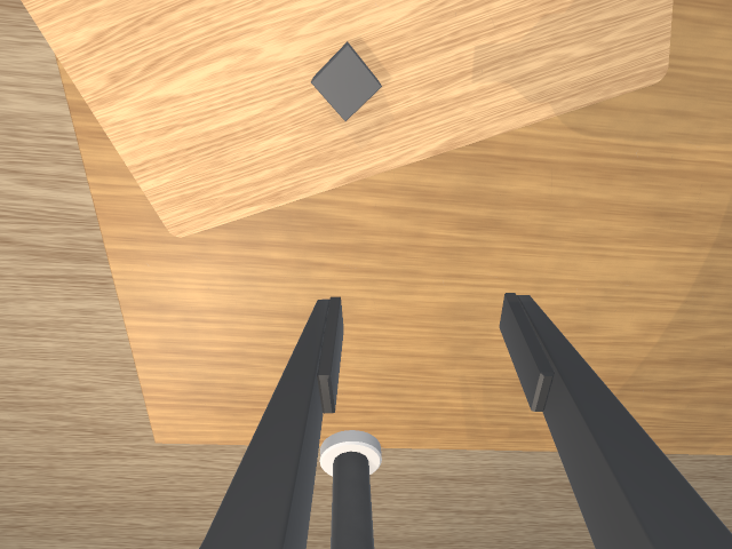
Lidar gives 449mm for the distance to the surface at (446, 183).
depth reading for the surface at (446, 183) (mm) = 449
